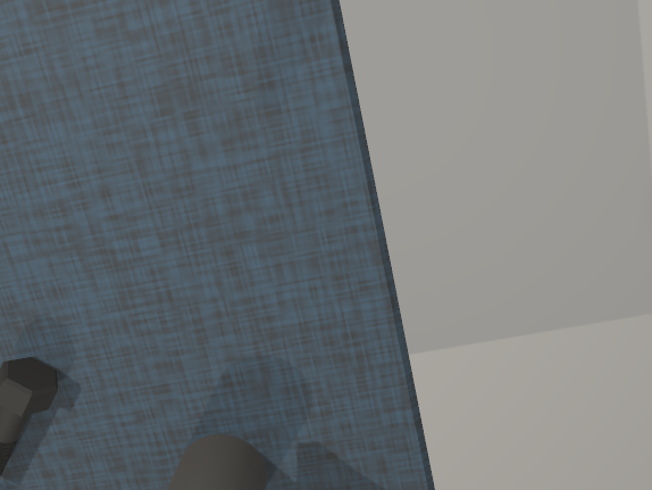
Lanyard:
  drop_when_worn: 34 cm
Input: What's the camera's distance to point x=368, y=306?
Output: The z-distance from the camera to point x=368, y=306 is 18 cm.
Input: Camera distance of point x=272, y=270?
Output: The depth of point x=272, y=270 is 17.8 cm.
